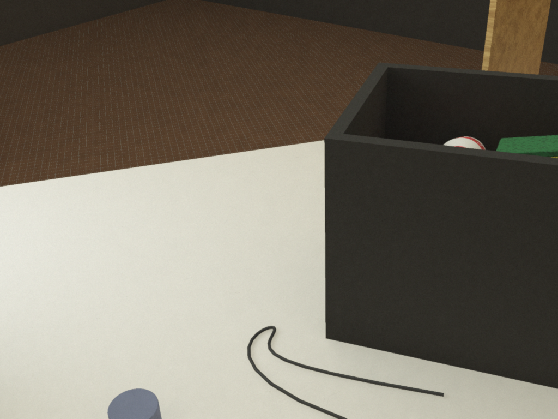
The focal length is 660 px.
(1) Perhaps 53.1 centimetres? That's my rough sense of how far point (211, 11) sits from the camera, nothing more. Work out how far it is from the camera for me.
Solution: 439.5 centimetres
